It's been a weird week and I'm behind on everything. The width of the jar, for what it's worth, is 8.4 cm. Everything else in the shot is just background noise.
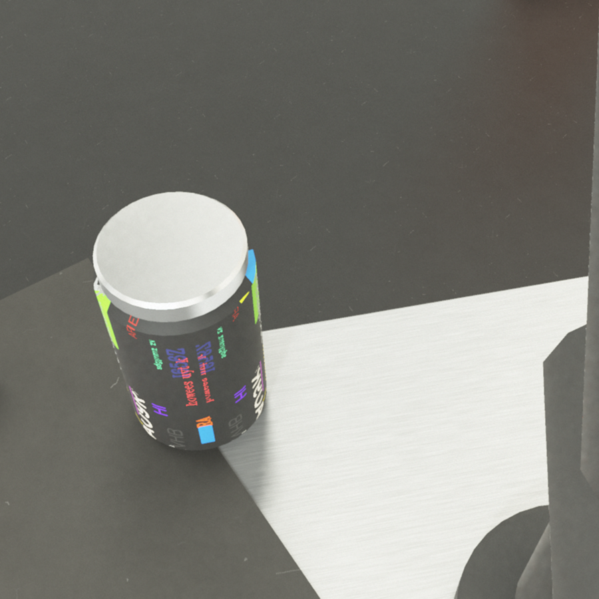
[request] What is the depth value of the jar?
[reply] 44.4 cm
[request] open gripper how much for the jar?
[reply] 8.4 cm
